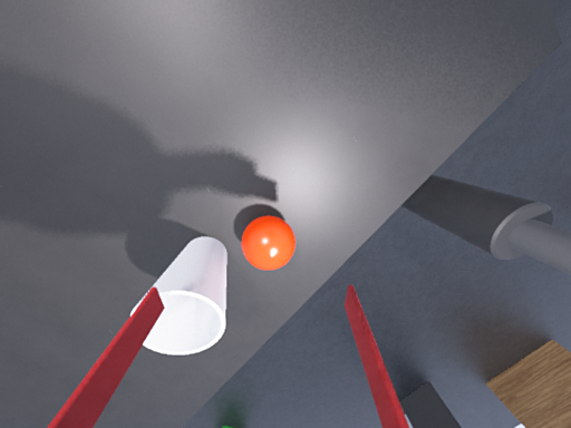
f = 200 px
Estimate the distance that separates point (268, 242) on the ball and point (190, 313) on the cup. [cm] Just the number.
10.4
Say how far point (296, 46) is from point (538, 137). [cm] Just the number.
145.6
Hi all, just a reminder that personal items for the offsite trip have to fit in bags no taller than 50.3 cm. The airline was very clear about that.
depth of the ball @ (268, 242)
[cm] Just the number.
18.7
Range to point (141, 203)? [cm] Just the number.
20.8
